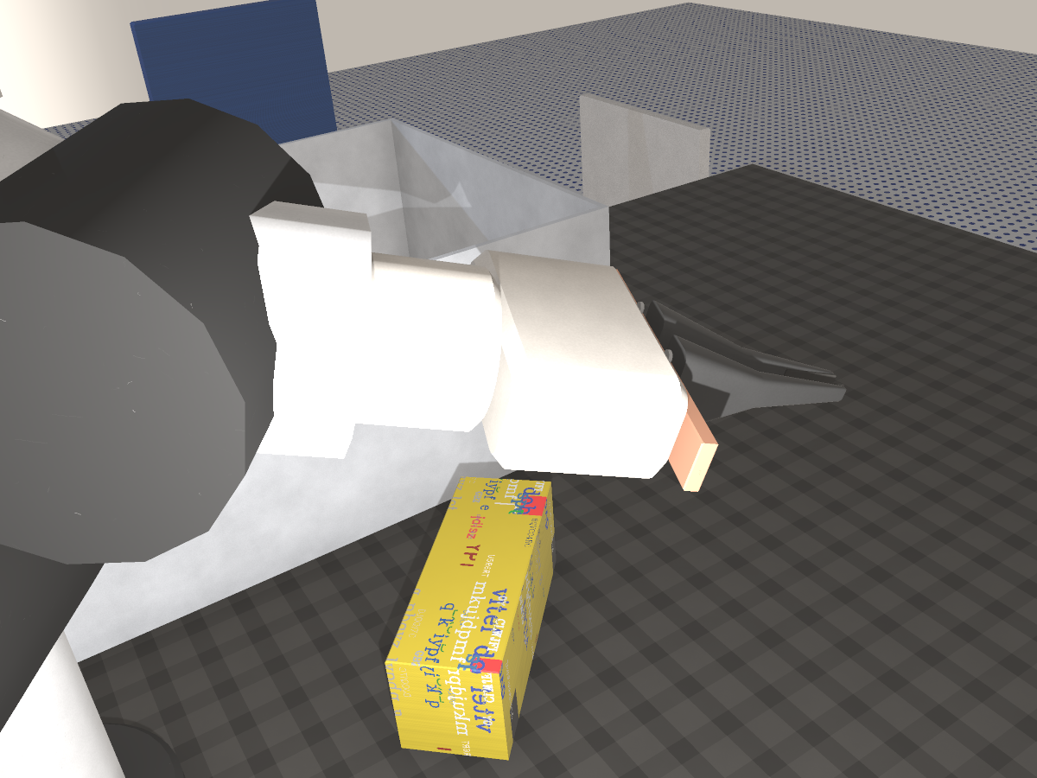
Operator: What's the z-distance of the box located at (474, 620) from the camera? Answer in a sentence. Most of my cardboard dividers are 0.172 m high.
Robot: It's roughly 0.603 m from the lens.
